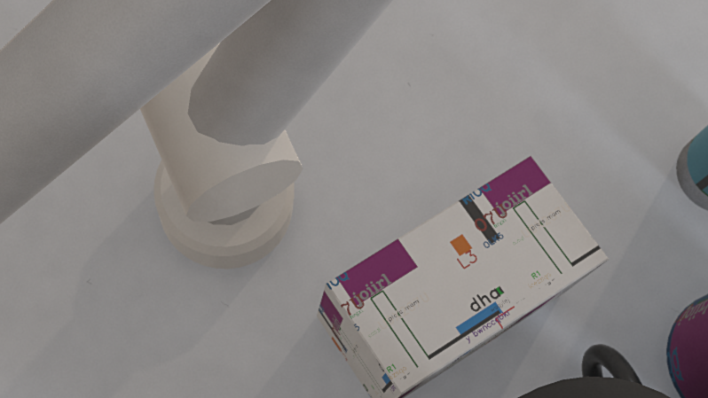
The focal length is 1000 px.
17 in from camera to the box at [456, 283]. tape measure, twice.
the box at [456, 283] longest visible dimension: 5 in
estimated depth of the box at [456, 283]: 17 in
